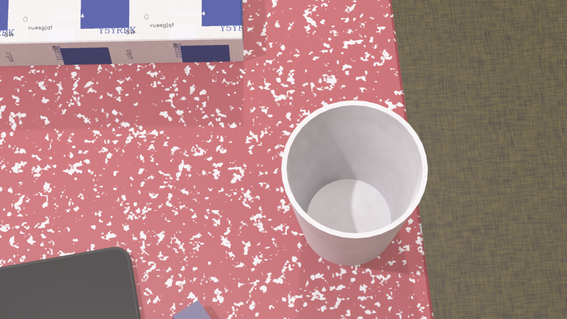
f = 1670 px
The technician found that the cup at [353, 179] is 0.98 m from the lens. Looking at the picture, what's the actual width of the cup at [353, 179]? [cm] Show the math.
Distance from the camera ~ 98.0 cm (your figure)
Opposite edges: (290, 135), (406, 220)
Apparent span = sqrt((406 - 290)**2 + (220 - 135)**2) = 144 px
Physical span = distance from the camera * apparent span / focal length = 98.0 * 144 / 1670 = 8.5 cm
